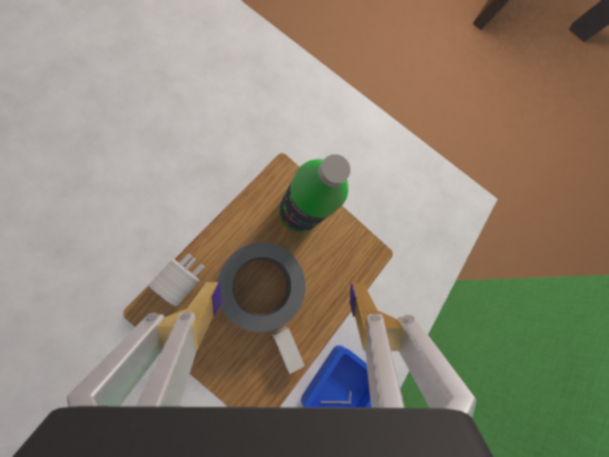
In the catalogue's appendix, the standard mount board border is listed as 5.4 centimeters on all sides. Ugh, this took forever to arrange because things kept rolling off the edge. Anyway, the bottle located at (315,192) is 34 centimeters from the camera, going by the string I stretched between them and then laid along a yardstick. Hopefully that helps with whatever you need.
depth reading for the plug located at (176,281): 40 centimeters
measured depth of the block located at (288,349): 43 centimeters
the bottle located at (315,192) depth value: 34 centimeters
